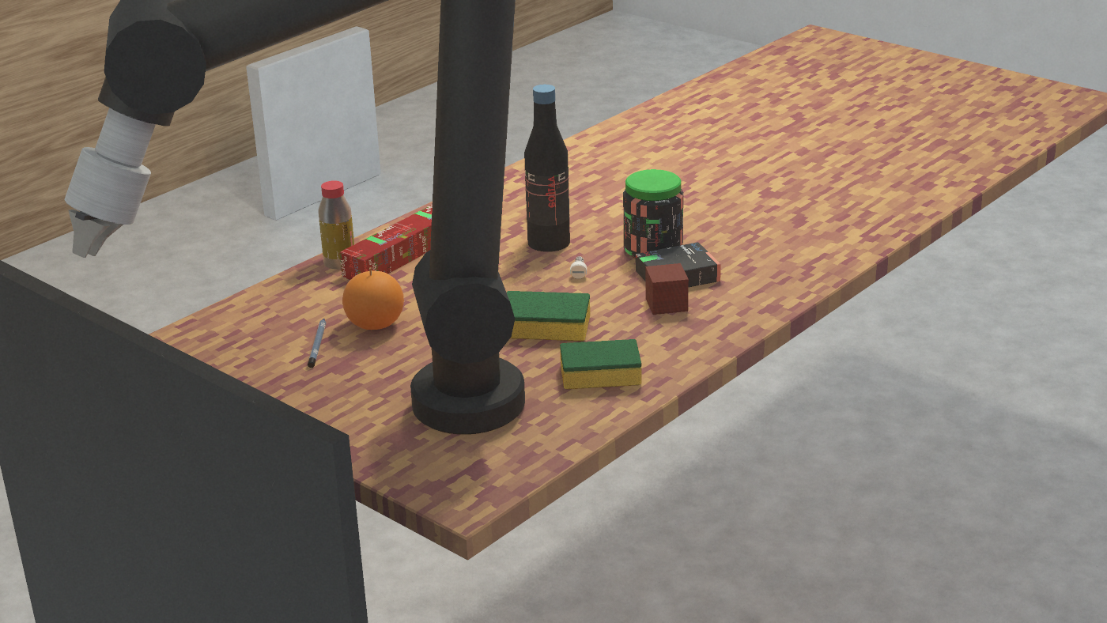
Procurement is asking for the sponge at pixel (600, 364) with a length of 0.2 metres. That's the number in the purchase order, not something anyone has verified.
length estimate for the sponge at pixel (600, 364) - 0.1 metres.
